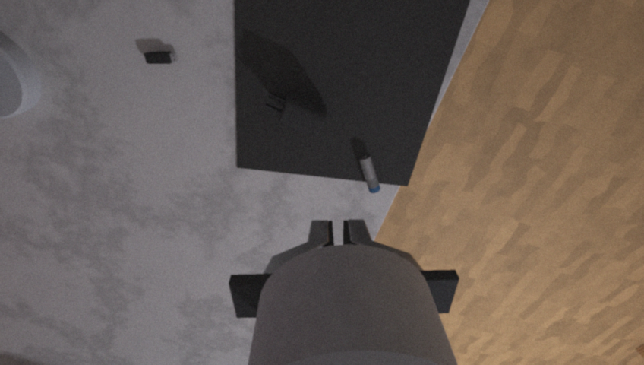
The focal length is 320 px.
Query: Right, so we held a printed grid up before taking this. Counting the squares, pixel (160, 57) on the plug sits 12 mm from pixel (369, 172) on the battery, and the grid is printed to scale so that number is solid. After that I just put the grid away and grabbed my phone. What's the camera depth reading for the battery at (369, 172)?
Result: The camera is 376 mm from the battery at (369, 172).
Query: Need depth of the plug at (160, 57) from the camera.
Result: It's roughly 311 mm from the lens.
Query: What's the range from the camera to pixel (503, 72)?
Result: Around 956 mm.
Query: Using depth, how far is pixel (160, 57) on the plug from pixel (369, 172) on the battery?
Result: It looks closer to 249 mm, so I'd double-check that 12 mm.
